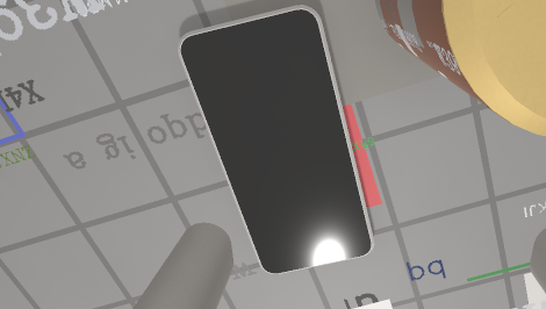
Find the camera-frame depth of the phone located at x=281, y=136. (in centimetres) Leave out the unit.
19.6
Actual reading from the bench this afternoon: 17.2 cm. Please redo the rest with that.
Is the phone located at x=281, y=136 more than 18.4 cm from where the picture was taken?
no
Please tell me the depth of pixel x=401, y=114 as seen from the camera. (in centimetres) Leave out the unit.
16.6
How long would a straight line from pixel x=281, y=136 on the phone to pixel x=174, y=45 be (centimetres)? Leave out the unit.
6
